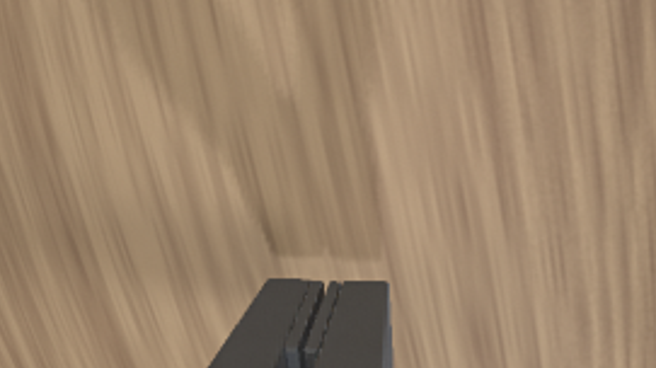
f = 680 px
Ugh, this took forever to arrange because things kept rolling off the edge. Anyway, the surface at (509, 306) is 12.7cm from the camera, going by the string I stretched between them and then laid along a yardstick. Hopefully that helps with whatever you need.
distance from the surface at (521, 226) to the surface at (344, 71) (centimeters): 4.3
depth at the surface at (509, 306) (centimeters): 12.7
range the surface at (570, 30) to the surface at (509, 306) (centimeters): 5.4
